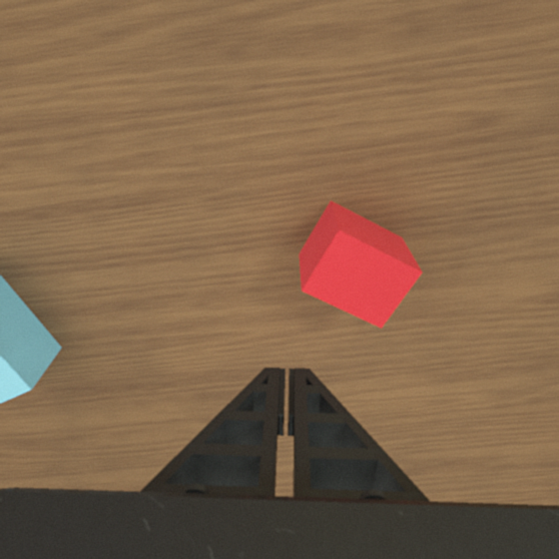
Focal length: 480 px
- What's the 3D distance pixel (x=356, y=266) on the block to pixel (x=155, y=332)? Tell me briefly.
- Pixel (x=356, y=266) on the block and pixel (x=155, y=332) are 13.3 cm apart.
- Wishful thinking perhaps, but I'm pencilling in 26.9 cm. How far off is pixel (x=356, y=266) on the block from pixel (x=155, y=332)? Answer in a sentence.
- The vector from pixel (x=356, y=266) on the block to pixel (x=155, y=332) has a length of 13.3 cm.
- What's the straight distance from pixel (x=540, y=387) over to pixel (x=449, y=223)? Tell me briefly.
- The Euclidean distance from pixel (x=540, y=387) to pixel (x=449, y=223) measures 13.1 cm.
